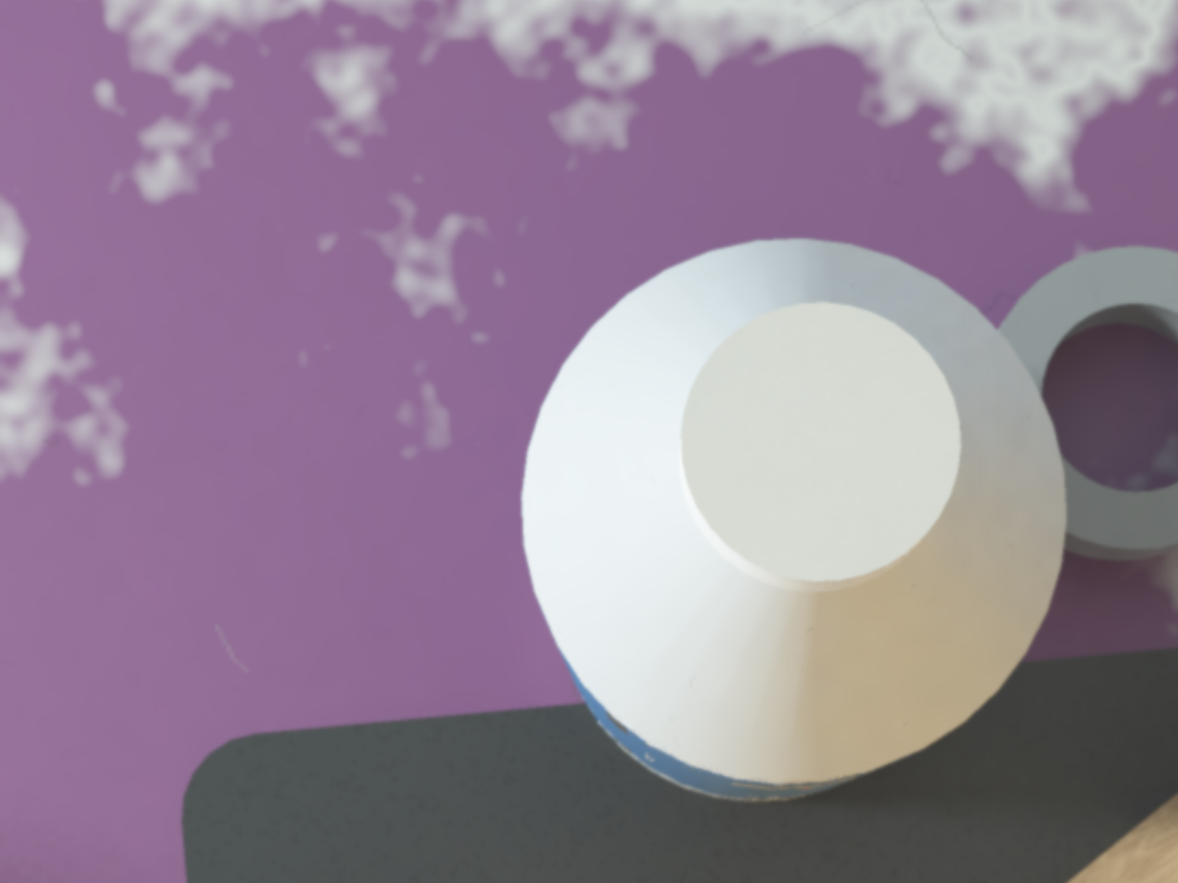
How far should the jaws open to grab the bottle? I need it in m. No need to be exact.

0.07

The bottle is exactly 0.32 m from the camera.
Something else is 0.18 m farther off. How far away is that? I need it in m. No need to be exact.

0.5

